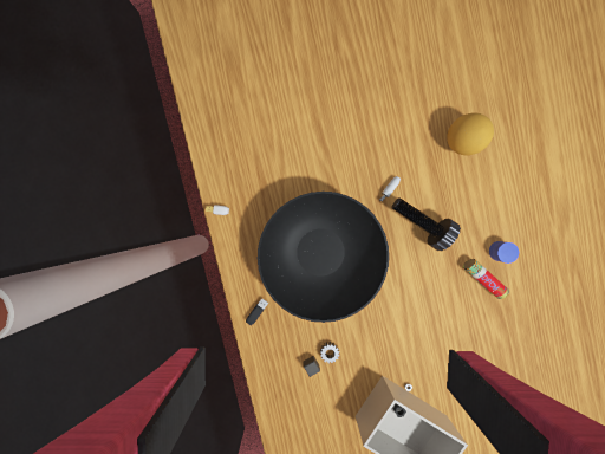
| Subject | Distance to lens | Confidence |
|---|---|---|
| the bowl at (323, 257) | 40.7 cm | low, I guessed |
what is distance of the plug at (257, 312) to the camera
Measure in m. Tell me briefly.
About 0.427 m.

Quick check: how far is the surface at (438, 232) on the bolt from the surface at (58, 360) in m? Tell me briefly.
About 0.694 m, straight-line.

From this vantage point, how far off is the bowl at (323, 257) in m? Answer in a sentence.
It's 0.429 m away.

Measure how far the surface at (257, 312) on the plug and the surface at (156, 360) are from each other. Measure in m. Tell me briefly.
Approximately 0.566 m.

